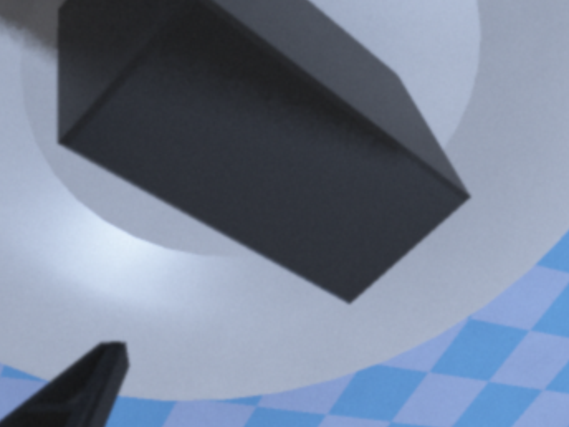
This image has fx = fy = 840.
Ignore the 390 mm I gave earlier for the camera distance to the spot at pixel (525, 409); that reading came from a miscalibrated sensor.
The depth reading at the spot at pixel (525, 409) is 332 mm.
